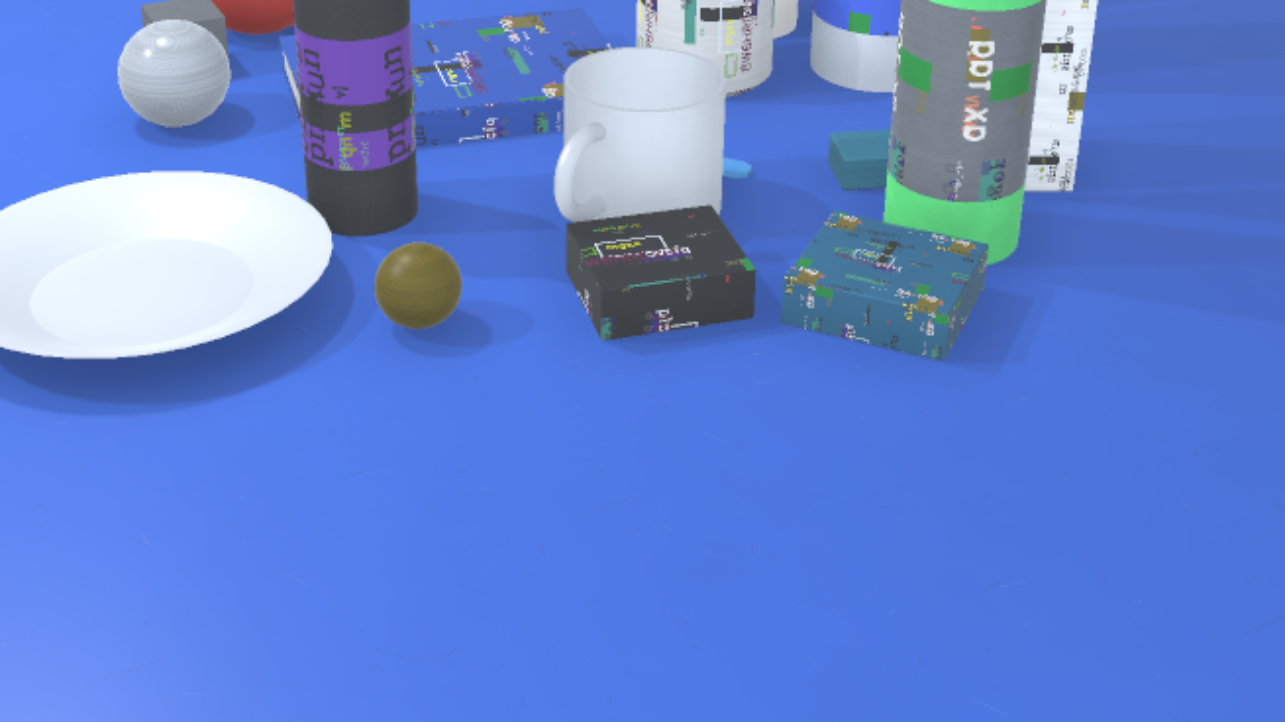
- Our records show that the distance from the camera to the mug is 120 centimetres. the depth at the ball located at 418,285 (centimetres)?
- 108.8 centimetres
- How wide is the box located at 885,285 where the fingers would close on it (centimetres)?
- 11.4 centimetres
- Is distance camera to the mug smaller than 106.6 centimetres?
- Nope
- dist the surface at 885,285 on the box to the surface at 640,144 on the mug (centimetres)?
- 19.4 centimetres
